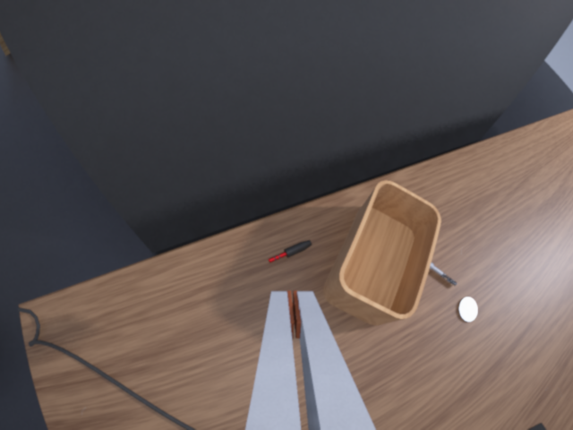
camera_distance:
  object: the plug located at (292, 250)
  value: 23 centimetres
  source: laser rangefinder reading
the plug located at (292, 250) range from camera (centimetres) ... 23
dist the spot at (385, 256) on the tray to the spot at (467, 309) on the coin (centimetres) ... 10
